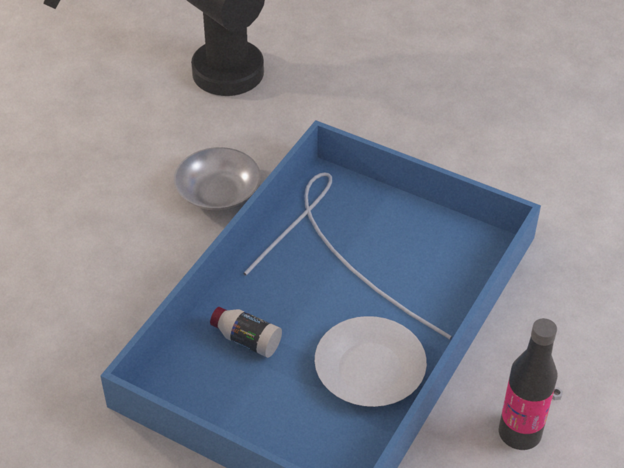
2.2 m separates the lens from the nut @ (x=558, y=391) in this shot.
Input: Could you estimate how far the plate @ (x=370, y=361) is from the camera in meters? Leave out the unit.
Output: 2.2
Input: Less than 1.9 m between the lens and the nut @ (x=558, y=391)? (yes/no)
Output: No.
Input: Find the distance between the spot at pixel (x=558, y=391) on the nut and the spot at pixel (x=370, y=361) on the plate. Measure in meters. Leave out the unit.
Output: 0.3
